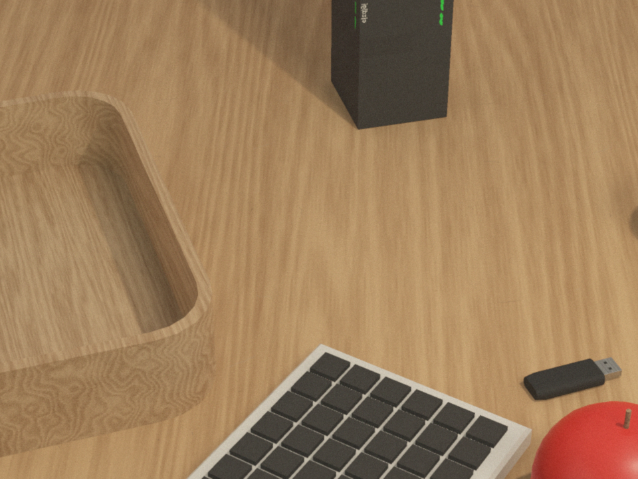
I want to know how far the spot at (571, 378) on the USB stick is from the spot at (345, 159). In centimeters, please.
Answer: about 26.2 centimeters
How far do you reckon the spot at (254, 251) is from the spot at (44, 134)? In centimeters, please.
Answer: about 16.9 centimeters
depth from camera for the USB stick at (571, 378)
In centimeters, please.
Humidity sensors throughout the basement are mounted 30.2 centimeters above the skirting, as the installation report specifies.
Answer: about 82.6 centimeters
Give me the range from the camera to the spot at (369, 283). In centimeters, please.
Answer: about 90.7 centimeters
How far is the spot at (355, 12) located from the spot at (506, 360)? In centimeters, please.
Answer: about 28.3 centimeters
